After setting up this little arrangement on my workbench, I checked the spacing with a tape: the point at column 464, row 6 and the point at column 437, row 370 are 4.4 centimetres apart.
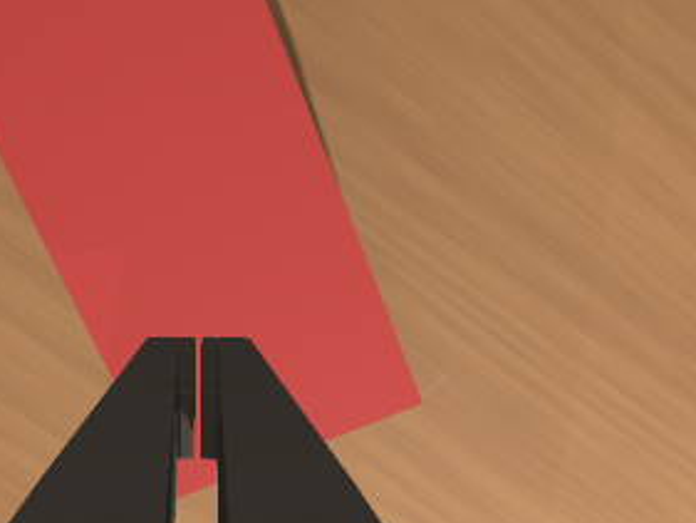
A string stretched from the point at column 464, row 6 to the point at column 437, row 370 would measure 4.4 centimetres.
